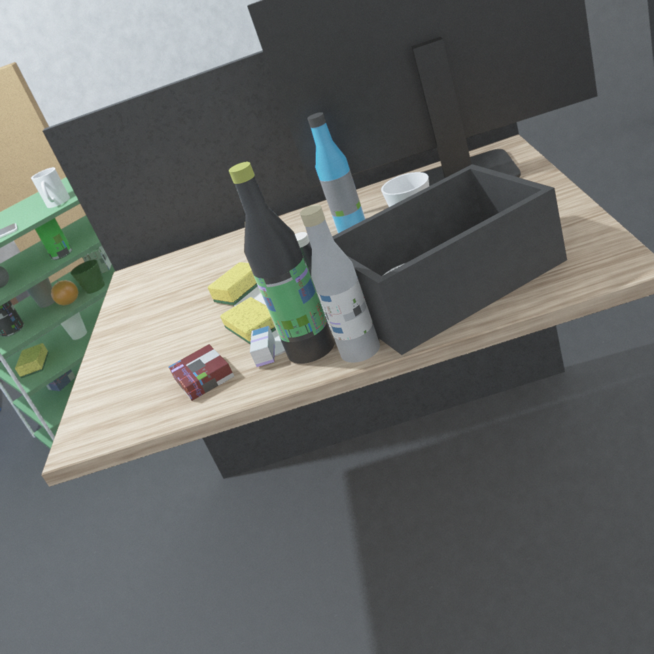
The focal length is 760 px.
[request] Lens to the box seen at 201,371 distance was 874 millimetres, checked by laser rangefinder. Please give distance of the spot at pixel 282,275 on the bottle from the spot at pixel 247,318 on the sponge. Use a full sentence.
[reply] The distance from the spot at pixel 282,275 on the bottle to the spot at pixel 247,318 on the sponge is 163 millimetres.
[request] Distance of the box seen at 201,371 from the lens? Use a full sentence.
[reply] The box seen at 201,371 is at a depth of 874 millimetres.
